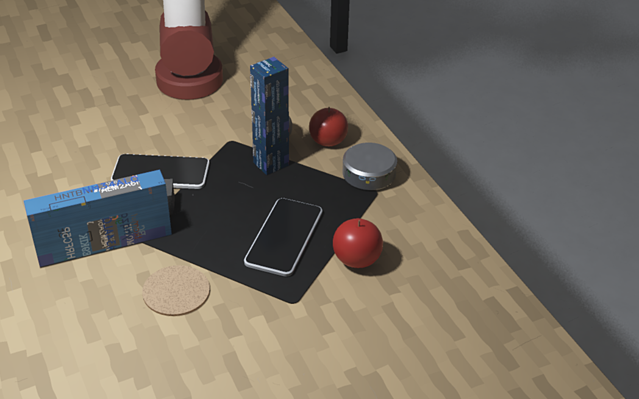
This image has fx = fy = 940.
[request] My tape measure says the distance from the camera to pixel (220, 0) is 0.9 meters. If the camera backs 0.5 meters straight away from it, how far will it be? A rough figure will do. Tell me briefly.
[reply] That comes to 1.4 meters.
